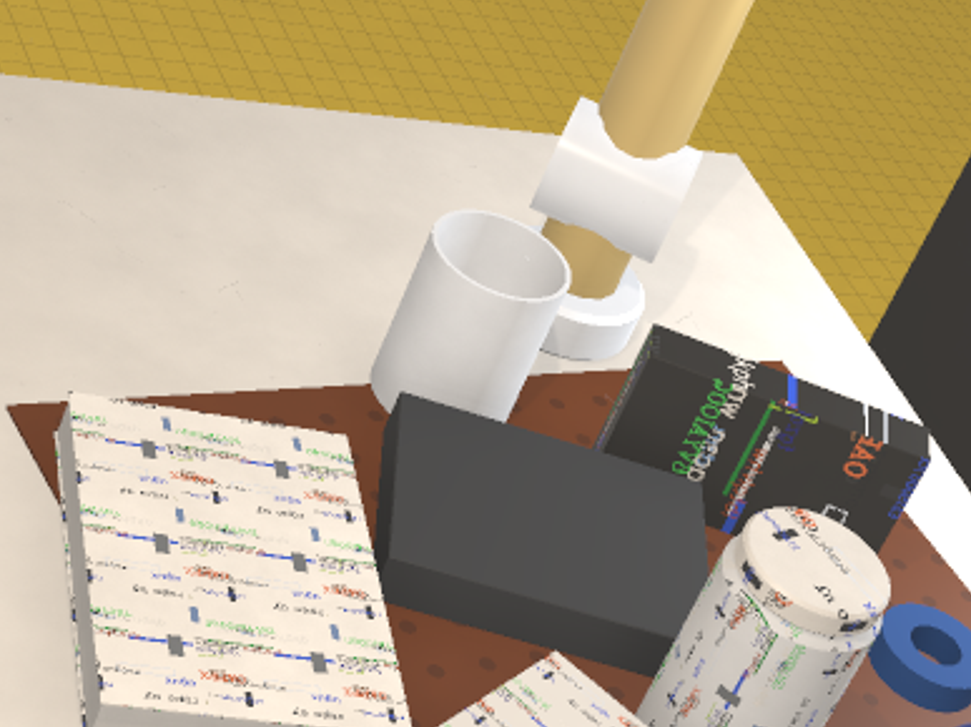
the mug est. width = 0.08 metres
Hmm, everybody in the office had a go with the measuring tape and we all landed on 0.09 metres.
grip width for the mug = 0.09 metres
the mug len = 0.13 metres
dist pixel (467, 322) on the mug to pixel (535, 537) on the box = 0.15 metres
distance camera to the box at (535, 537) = 1.64 metres
